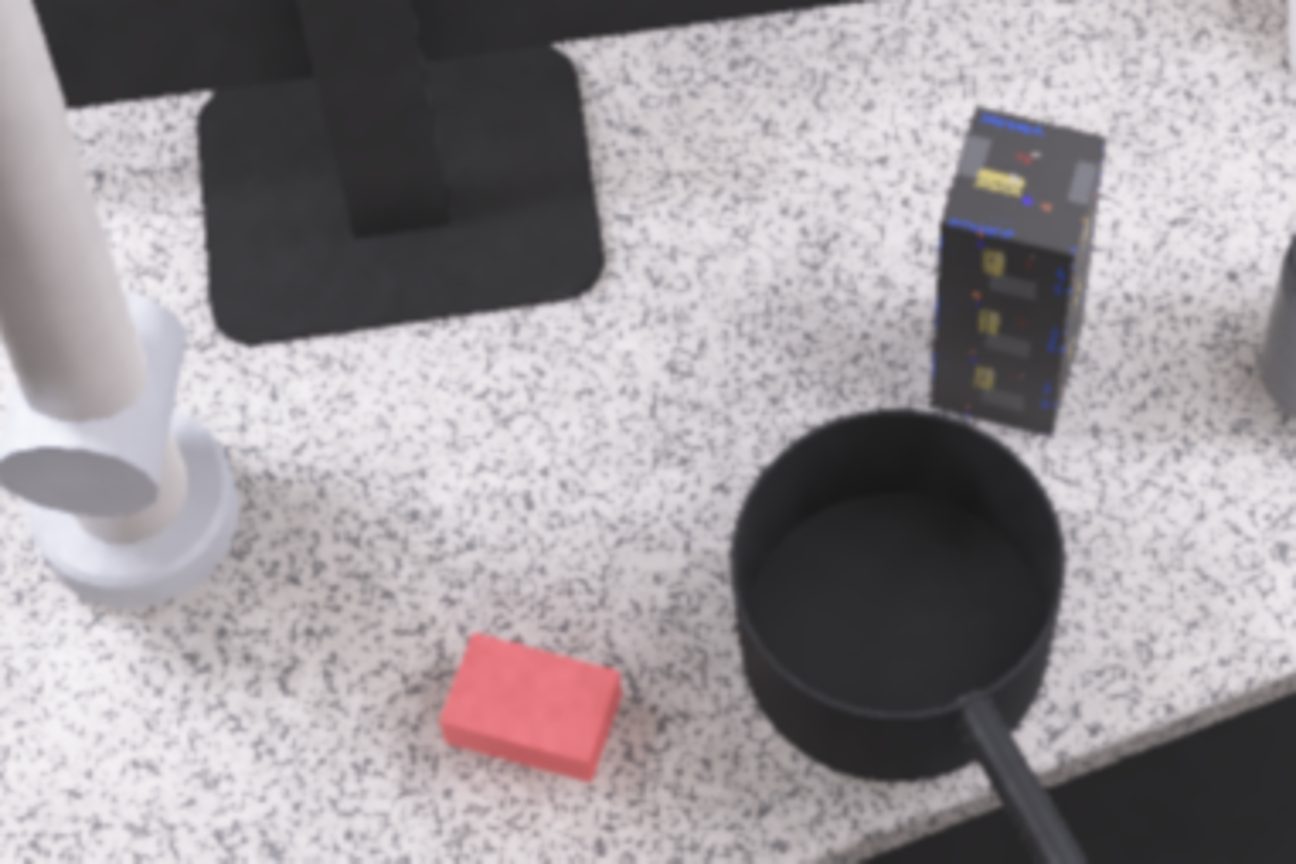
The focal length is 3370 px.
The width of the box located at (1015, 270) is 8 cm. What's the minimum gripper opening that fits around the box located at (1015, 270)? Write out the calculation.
Actual span ≈ 8.0 cm (given)
No estimate is needed, so the answer is 8.0 cm.
